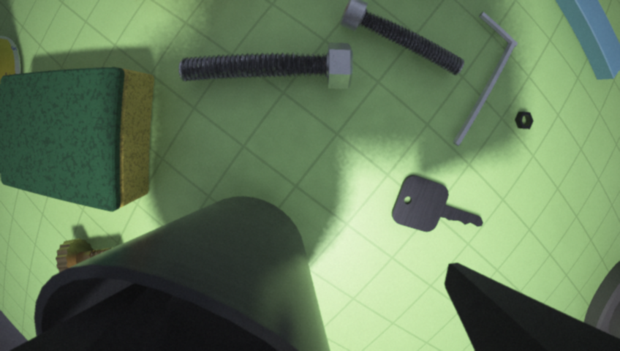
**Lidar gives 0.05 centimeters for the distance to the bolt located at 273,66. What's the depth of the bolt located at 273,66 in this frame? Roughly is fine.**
About 13 centimeters, going by the photo. Is 0.05 centimeters a typo?

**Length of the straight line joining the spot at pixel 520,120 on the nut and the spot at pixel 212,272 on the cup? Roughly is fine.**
17 centimeters

